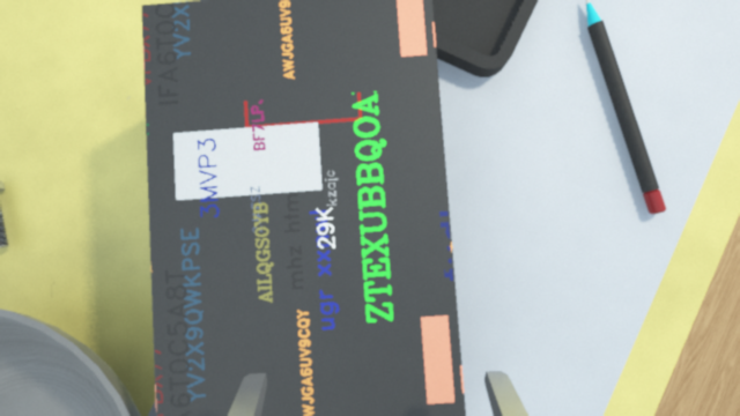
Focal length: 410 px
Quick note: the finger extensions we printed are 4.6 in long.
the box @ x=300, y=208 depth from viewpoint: 6 in
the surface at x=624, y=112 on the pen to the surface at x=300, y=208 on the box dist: 7.2 in
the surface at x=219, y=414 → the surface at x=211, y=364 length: 0.7 in
